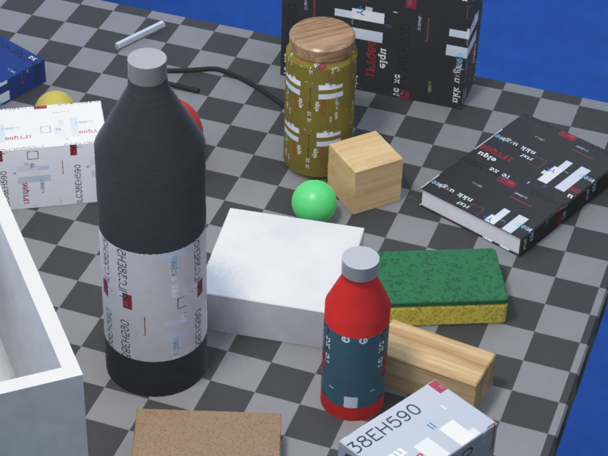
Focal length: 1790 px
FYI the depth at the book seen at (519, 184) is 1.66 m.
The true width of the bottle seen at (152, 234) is 0.08 m.
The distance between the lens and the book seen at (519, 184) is 1.66 m.
